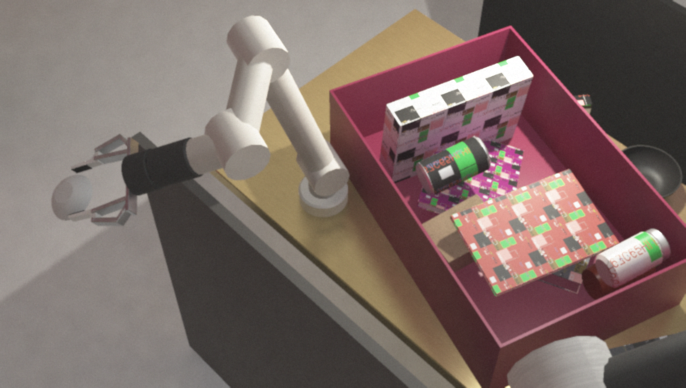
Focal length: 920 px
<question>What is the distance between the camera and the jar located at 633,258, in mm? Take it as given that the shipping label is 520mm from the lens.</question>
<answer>1528</answer>
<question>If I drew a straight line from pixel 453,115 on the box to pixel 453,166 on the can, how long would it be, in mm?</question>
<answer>116</answer>
